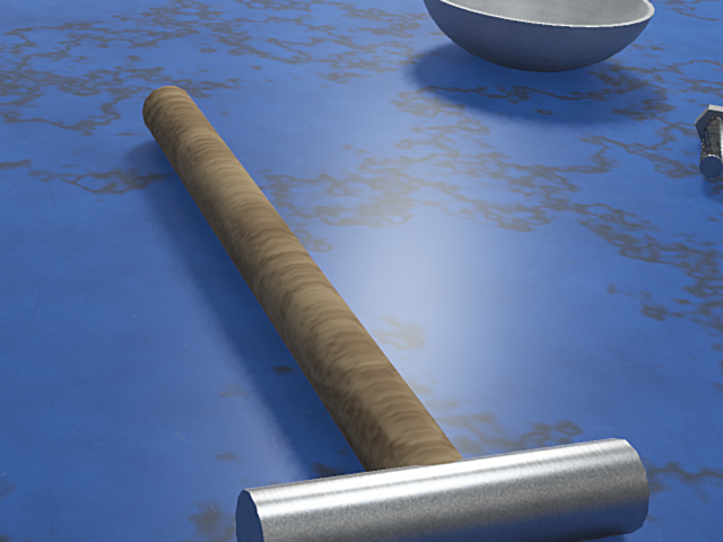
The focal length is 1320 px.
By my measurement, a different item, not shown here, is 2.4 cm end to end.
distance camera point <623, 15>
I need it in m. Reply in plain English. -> I'd estimate 0.824 metres.
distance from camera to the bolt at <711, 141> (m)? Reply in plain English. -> The depth is 0.654 metres.
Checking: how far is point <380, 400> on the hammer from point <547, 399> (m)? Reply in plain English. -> approx 0.081 metres
